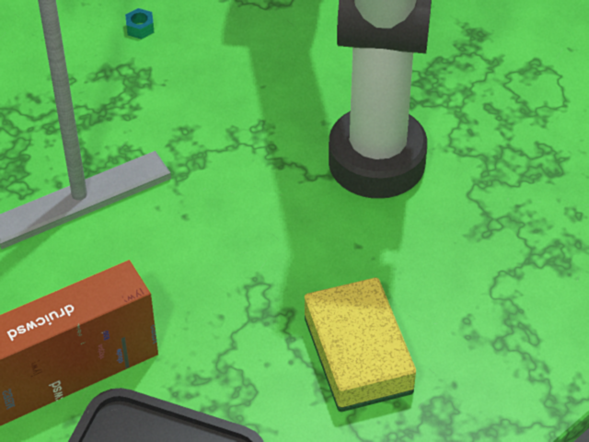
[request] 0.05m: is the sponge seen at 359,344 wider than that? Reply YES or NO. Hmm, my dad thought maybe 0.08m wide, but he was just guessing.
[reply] YES
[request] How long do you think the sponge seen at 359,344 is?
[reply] 0.1m
